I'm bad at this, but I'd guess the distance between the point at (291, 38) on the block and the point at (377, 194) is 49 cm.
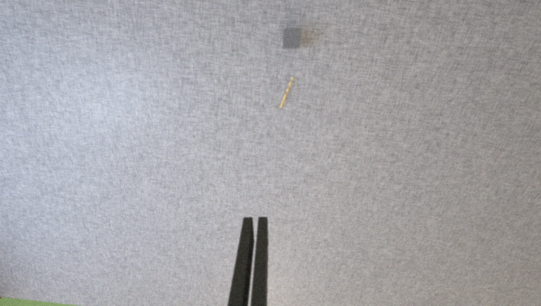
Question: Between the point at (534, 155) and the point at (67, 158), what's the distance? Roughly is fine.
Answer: 88 cm

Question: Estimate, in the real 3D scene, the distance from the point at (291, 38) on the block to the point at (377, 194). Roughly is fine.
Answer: 33 cm

